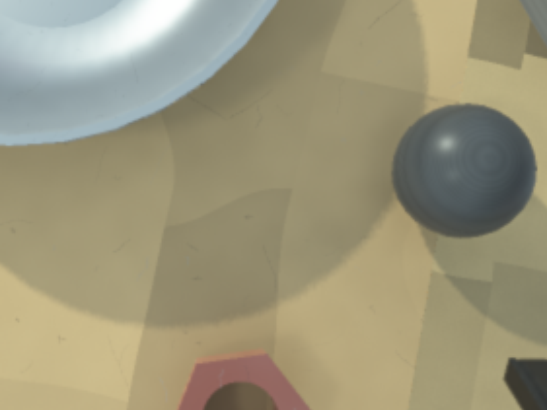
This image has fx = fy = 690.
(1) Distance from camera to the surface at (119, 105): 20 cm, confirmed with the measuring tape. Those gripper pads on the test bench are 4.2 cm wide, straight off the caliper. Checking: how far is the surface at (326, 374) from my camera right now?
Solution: 21.9 cm
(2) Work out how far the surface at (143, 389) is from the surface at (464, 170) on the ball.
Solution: 11.5 cm
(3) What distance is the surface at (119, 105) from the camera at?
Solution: 20 cm
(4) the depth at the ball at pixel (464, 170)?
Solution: 19.2 cm
